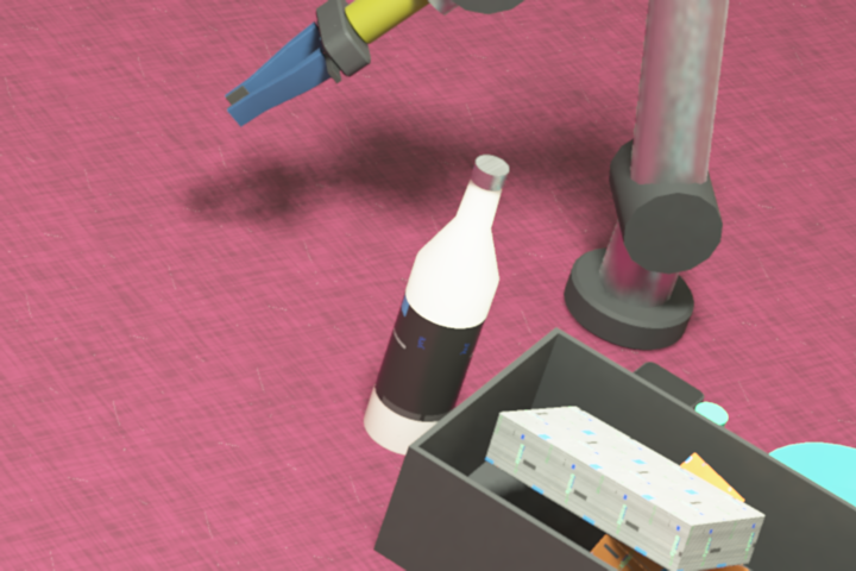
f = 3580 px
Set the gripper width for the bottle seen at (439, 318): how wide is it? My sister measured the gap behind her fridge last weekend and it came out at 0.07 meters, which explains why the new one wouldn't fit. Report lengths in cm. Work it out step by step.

Distance from the camera ≈ 317.8 cm
Endpoints: (405, 291), (485, 317)
Size in the image = sqrt((485 - 405)^2 + (317 - 291)^2) = 84 px
Physical size = distance from the camera * size in the image / focal length = 317.8 * 84 / 3580 = 7.5 cm
